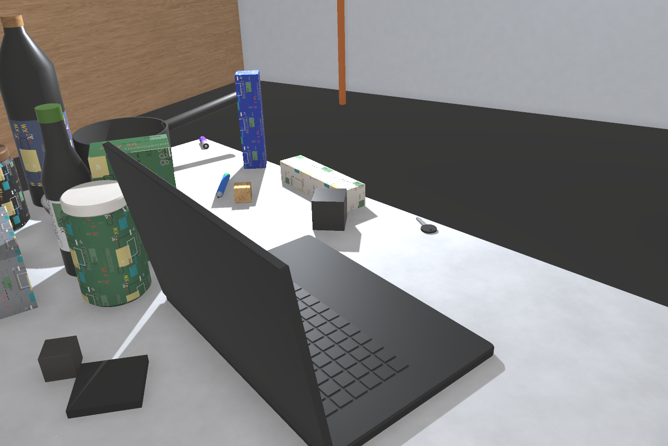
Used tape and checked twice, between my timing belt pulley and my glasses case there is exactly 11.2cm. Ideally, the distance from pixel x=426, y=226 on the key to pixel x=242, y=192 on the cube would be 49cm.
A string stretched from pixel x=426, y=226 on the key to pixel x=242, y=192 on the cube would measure 32cm.
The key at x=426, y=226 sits 88.9cm from the camera.
